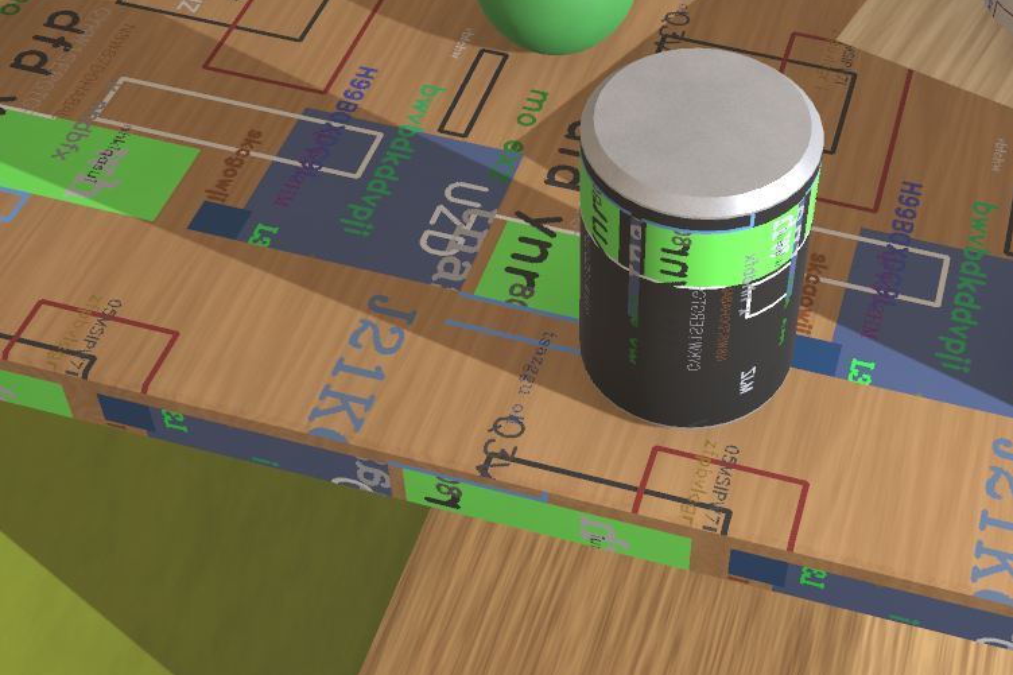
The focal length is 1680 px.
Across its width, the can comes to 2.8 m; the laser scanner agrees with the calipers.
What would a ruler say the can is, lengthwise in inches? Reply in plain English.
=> Approximately 4.9 inches.
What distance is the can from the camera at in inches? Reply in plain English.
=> Somewhere near 19.2 inches.
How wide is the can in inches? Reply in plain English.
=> That 2.8 m doesn't fit this picture. I'd estimate 2.8 inches.
